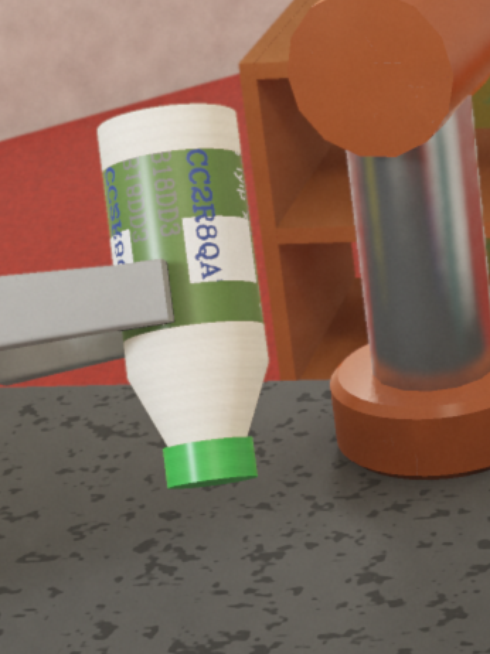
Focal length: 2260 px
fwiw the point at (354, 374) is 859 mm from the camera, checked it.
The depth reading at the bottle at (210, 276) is 627 mm.
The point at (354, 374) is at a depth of 859 mm.
